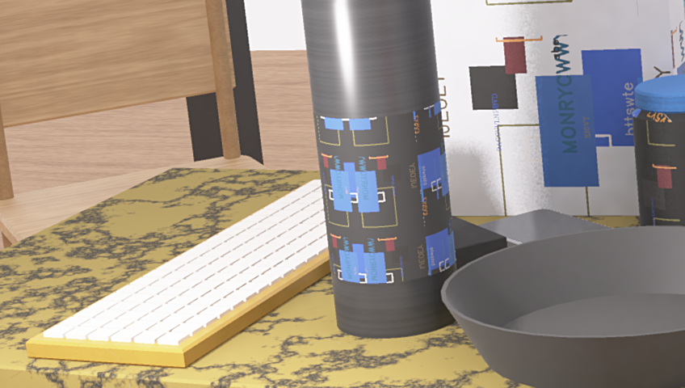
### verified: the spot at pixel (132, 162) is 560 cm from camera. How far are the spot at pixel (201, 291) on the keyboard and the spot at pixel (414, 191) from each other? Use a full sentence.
Between the spot at pixel (201, 291) on the keyboard and the spot at pixel (414, 191), the distance is 21 cm.

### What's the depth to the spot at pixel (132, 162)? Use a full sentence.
The camera is separated from the spot at pixel (132, 162) by 560 cm.

